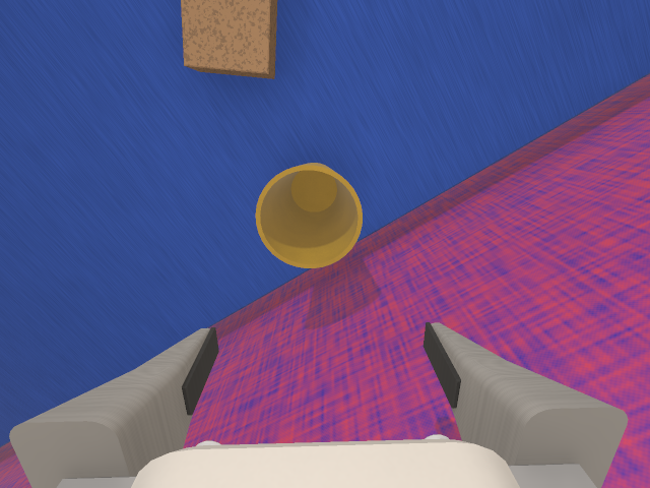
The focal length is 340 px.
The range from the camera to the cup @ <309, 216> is 301mm.
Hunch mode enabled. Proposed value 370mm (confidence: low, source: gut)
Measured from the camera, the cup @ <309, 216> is 301mm away.
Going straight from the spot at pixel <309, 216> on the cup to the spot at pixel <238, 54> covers 135mm.
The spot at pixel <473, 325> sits 184mm from the camera.
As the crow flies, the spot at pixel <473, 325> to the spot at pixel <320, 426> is 101mm.
